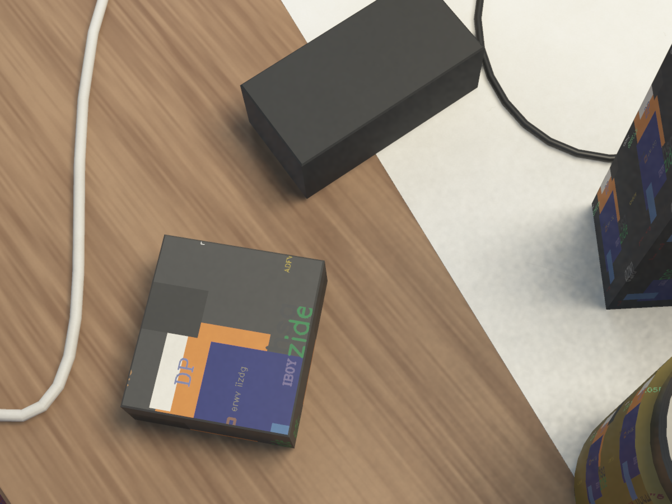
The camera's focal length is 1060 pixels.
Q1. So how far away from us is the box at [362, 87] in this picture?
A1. 0.485 m

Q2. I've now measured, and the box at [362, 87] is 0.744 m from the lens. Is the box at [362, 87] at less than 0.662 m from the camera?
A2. no

